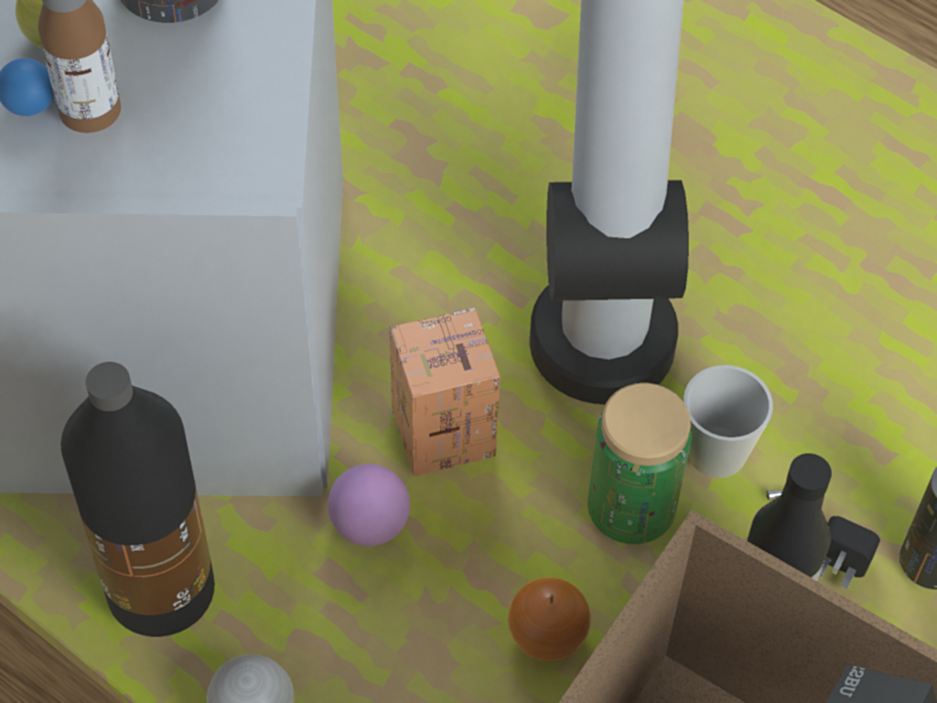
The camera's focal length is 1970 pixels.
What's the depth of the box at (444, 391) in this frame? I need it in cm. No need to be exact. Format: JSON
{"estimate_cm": 156}

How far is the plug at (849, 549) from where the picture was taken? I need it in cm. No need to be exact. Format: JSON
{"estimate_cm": 158}

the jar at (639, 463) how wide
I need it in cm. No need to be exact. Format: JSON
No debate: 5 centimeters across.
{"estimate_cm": 5}

